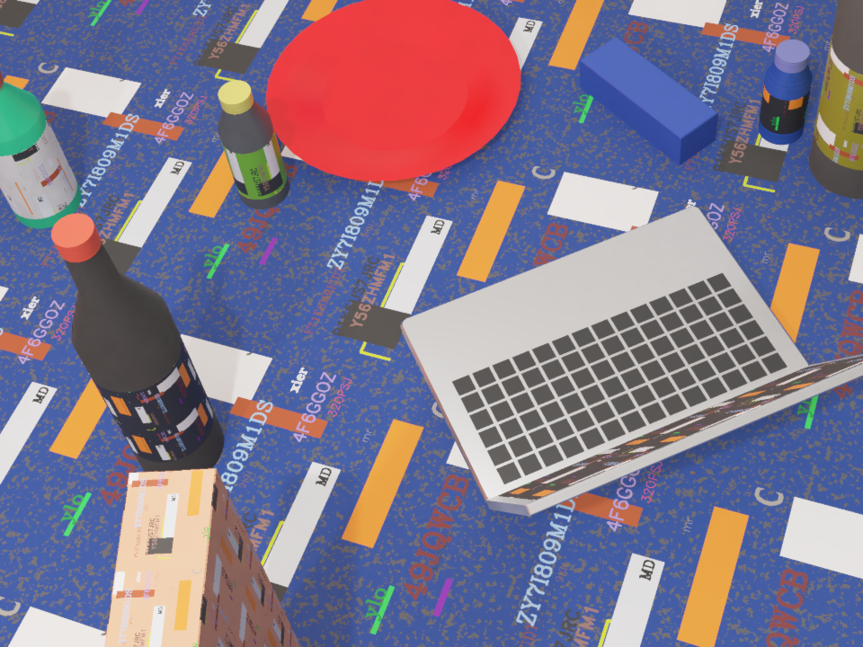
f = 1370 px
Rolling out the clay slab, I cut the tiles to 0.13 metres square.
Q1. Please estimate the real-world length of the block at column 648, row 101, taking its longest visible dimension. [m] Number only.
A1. 0.15

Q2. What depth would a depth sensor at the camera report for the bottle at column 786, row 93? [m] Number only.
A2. 1.264

